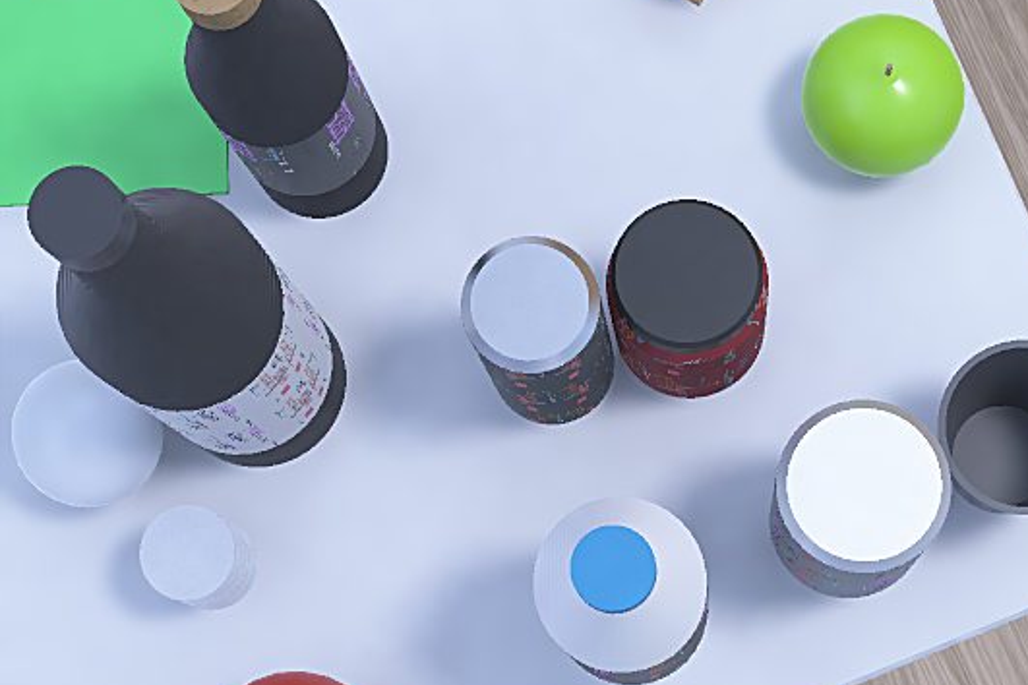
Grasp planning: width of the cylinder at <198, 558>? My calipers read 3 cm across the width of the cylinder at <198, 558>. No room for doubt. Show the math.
Real size = 3.0 cm, as given
So the width is 3.0 cm.
